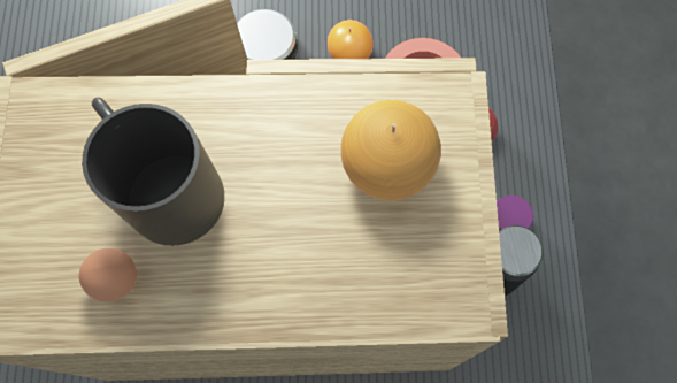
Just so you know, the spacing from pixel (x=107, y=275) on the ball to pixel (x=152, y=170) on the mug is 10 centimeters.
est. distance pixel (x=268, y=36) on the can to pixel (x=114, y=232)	44.5 centimeters
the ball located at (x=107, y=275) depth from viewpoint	48.8 centimeters
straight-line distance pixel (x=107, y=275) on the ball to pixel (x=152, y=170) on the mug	10 centimeters
